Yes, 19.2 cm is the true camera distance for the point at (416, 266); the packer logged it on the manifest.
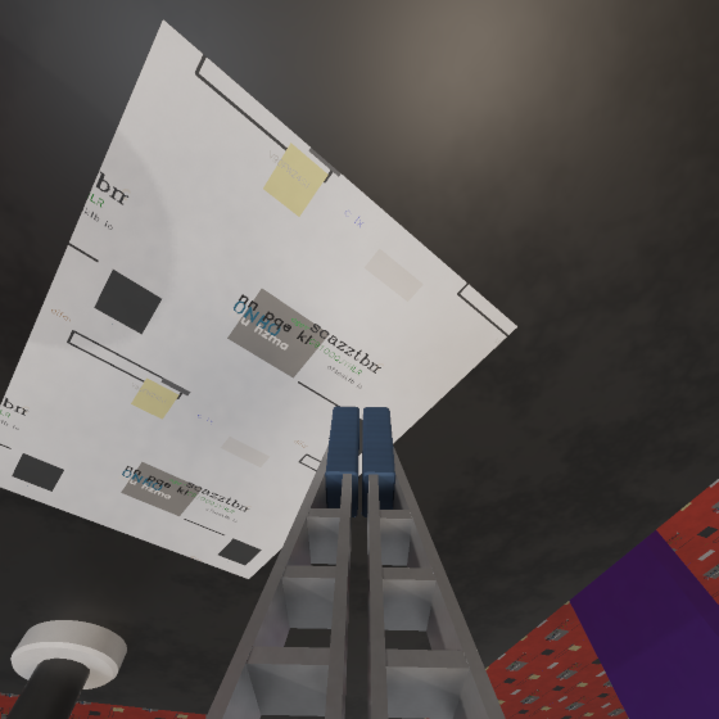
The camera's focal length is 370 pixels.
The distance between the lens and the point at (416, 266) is 19.2 cm.
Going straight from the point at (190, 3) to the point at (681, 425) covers 35.4 cm.
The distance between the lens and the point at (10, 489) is 25.6 cm.
